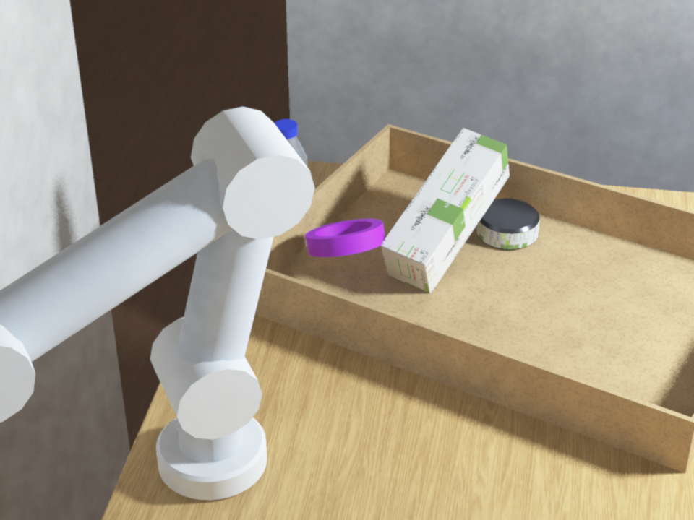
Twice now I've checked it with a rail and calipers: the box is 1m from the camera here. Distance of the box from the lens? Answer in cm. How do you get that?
Distance from the camera ≈ 100.0 cm, as given
No estimate is needed, so the answer is 100.0 cm.
